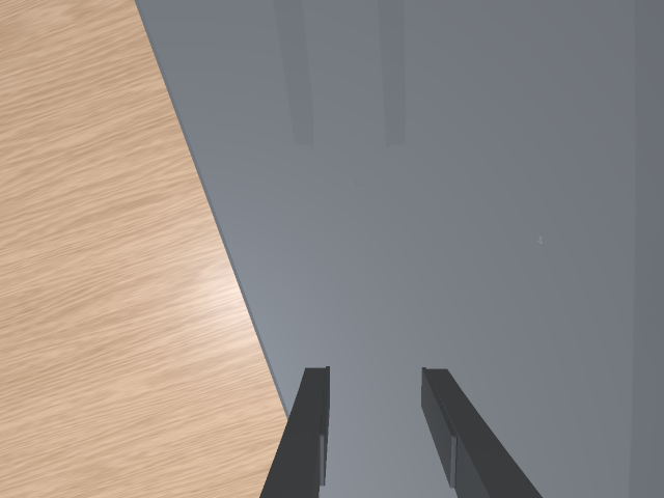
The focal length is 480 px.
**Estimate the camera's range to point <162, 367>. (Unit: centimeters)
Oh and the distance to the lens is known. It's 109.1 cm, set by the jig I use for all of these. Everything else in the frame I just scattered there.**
109.1 cm

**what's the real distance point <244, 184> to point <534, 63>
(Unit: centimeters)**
13.3 cm

